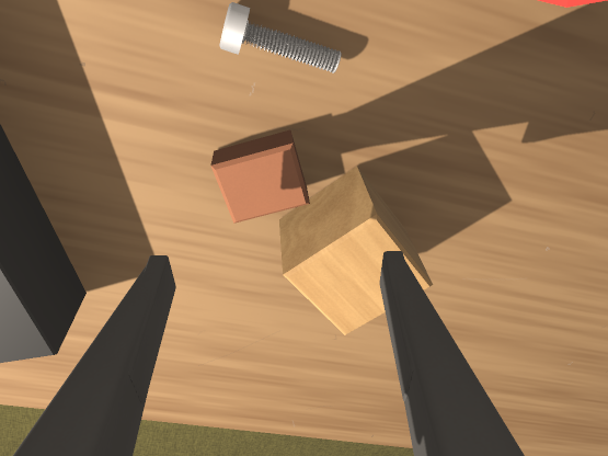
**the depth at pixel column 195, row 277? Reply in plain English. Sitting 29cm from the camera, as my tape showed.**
The distance between the lens and pixel column 195, row 277 is 29cm.

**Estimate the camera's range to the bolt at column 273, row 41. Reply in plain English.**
In camera coordinates, the bolt at column 273, row 41 has a depth of 20.5cm.

